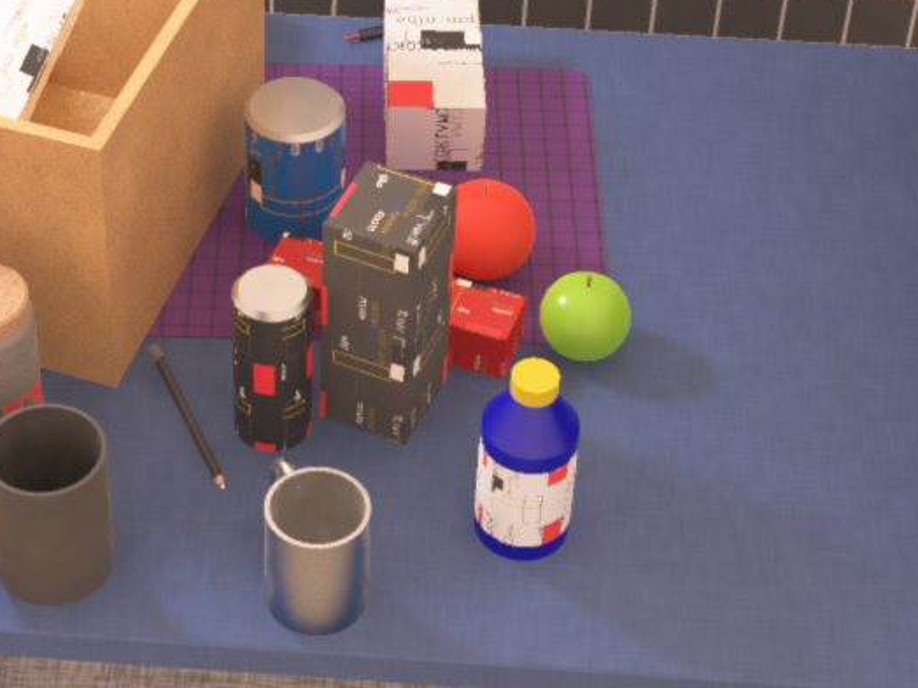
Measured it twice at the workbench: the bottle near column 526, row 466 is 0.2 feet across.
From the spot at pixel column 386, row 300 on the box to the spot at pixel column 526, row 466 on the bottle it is 0.5 feet.
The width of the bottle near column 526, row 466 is 0.2 feet.
